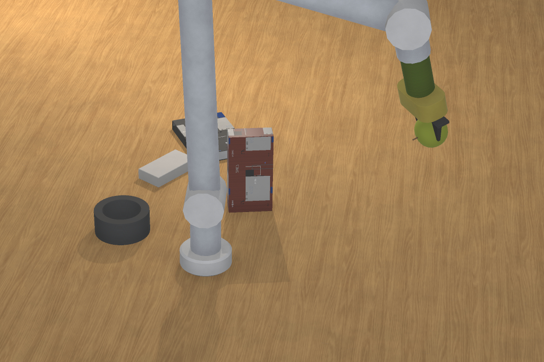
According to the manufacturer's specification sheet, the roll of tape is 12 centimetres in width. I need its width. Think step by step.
True size = 12.0 cm (as stated)
No estimate is needed, so the answer is 12.0 cm.
